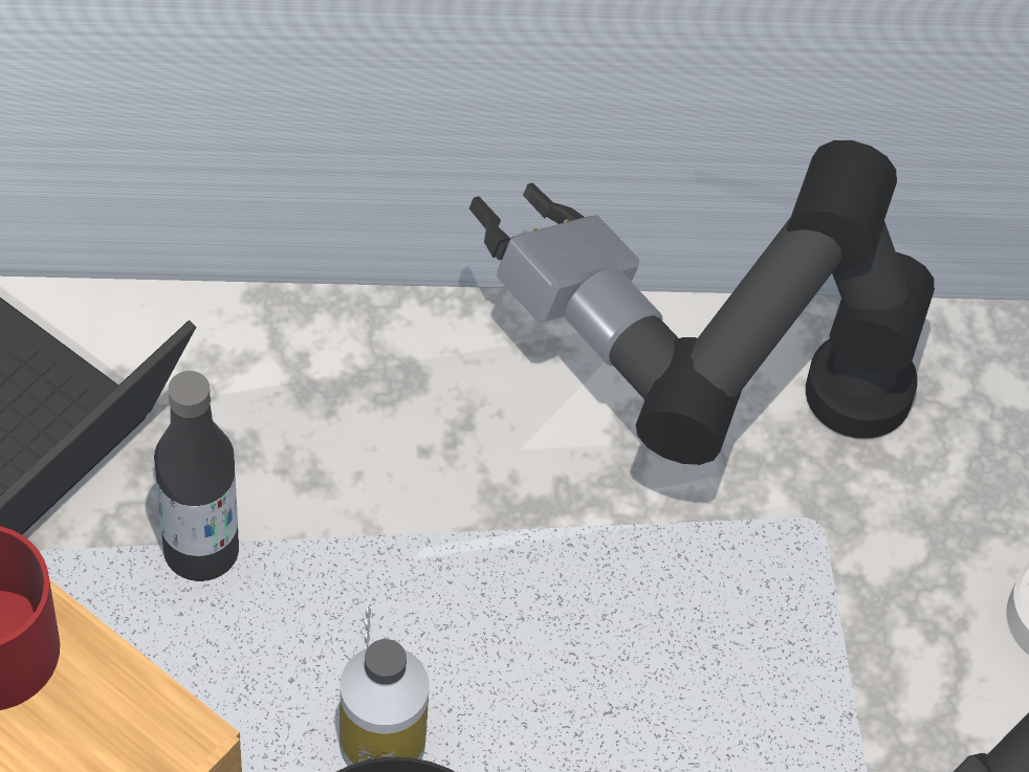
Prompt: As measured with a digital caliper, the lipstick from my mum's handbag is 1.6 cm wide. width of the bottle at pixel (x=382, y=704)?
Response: 6 cm

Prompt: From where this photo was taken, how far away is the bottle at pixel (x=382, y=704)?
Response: 197 cm

